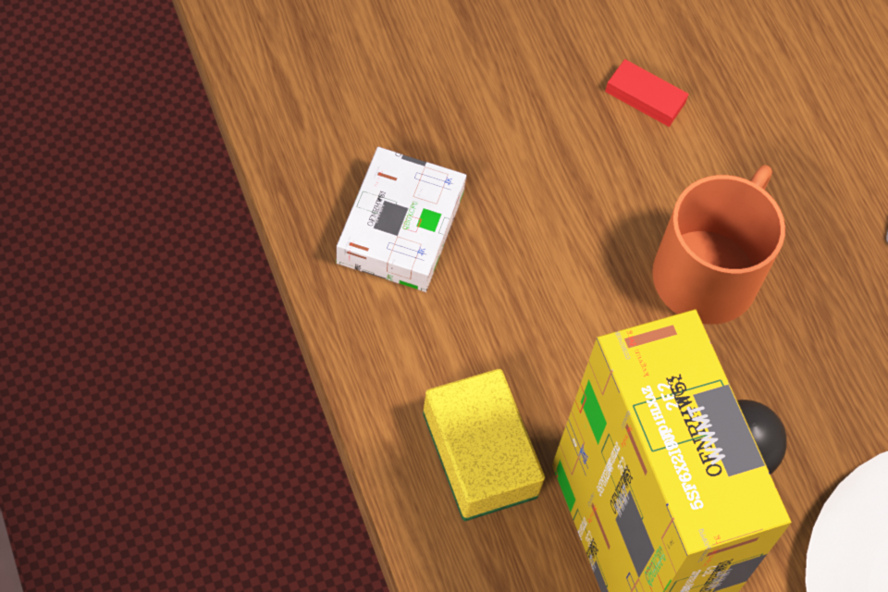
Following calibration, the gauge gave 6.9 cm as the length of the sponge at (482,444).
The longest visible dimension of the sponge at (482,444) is 6.9 cm.
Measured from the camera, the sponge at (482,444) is 83.7 cm away.
